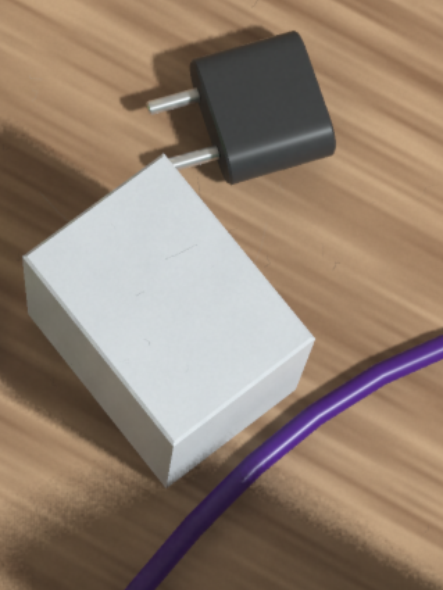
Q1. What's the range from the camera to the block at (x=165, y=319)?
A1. 0.598 m

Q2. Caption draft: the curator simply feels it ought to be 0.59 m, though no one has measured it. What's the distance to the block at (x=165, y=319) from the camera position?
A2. 0.598 m

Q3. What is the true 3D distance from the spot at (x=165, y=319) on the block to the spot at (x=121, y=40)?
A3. 0.122 m

